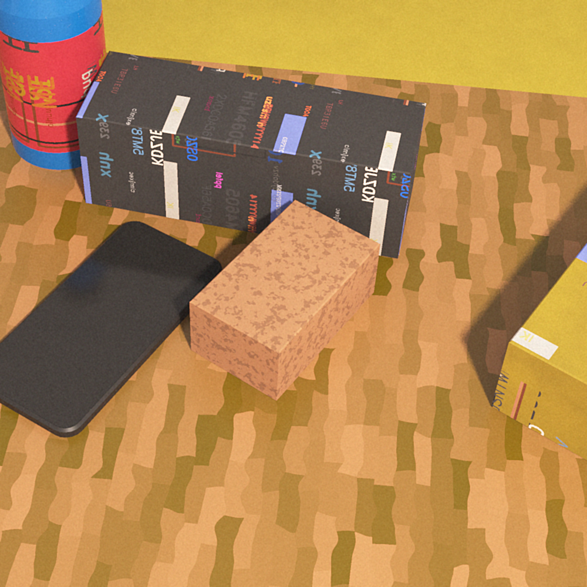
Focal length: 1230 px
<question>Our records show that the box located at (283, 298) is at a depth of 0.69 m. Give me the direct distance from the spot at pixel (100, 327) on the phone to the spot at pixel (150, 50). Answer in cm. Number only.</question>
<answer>159.7</answer>
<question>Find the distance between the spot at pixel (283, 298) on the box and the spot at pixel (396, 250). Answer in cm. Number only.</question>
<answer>10.9</answer>
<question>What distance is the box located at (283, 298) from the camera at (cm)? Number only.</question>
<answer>69</answer>
